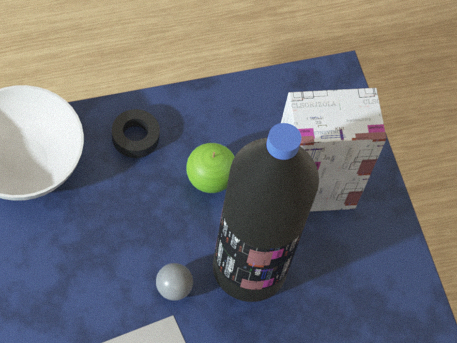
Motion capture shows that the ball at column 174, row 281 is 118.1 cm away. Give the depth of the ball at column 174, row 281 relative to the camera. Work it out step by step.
Distance from the camera = 118.1 cm (given)
So the depth is 118.1 cm.
